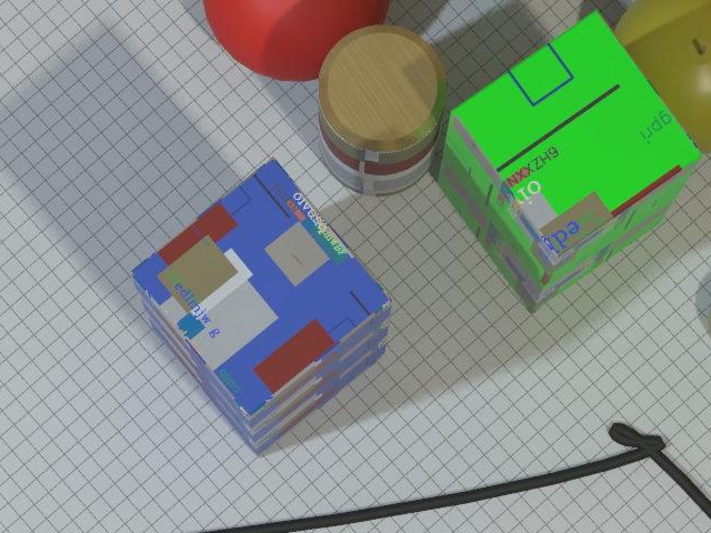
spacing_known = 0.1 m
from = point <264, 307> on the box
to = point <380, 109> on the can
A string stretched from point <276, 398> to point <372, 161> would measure 0.12 m.
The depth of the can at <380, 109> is 1.22 m.
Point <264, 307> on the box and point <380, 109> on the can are 0.1 m apart.
